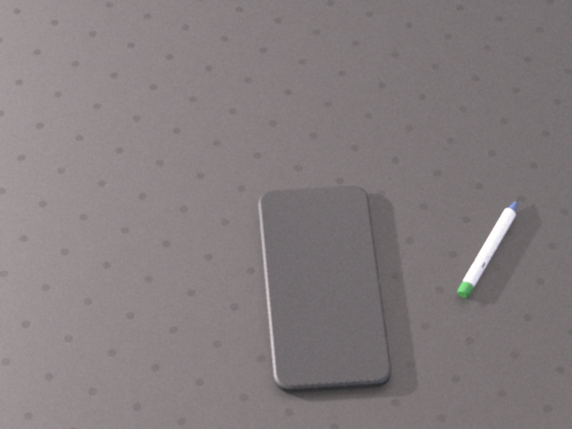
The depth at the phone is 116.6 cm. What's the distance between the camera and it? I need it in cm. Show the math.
Depth = 116.6 cm, as given
So the depth is 116.6 cm.
